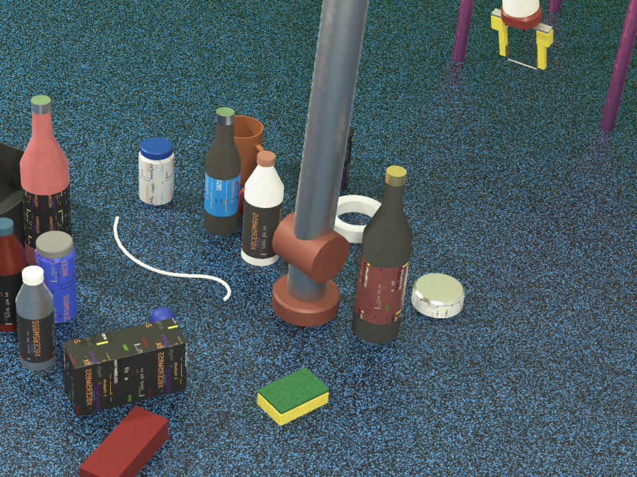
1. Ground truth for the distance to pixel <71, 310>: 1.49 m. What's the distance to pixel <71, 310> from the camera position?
That's given as 1.49 m.
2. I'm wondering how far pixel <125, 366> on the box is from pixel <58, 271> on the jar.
I get 0.15 m.
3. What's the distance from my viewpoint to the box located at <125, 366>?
Depth: 1.37 m.
